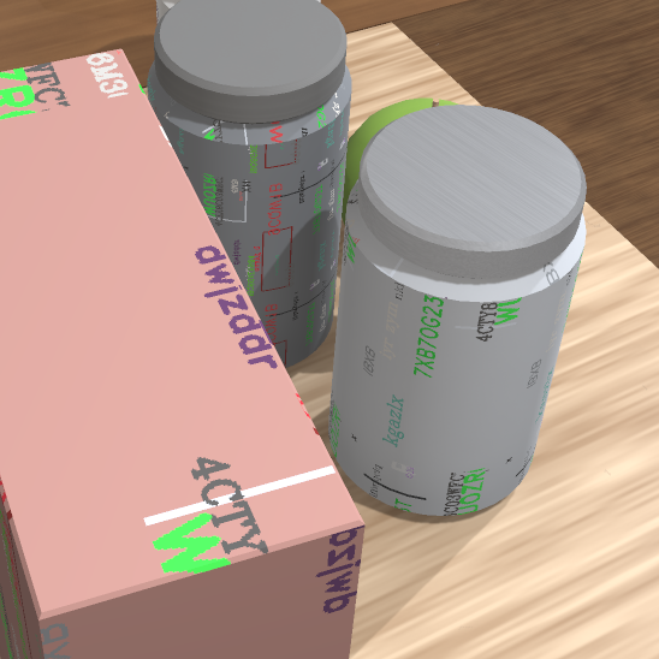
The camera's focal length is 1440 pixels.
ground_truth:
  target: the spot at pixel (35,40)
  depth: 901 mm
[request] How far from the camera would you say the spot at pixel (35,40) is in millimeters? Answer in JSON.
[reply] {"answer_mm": 901}
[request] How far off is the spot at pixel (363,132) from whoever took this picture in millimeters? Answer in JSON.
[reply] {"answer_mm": 736}
